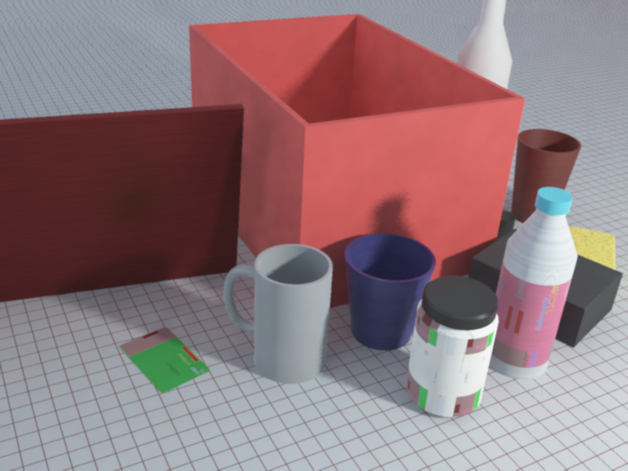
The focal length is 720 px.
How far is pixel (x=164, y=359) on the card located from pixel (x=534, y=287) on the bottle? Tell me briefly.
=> ~36.2 centimetres
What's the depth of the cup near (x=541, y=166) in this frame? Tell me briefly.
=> The camera is 93.2 centimetres from the cup near (x=541, y=166).
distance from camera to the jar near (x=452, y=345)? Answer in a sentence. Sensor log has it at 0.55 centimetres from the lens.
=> It looks closer to 61.4 centimetres, so I'd double-check that 0.55 centimetres.
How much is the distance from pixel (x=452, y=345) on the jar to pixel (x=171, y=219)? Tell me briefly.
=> About 33.3 centimetres.
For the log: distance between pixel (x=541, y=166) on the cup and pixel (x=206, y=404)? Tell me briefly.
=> I'd say 53.7 centimetres.
